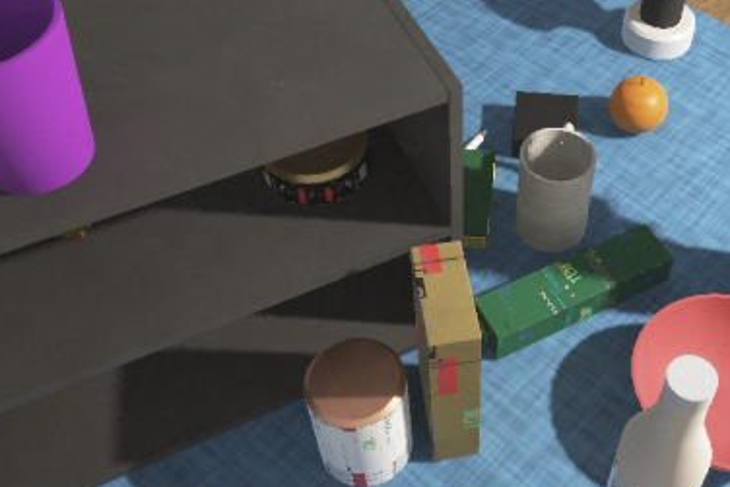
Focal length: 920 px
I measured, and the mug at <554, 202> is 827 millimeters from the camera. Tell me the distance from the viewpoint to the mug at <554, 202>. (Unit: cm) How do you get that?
Distance ≈ 82.7 cm (from the question)
So the depth is 82.7 cm.
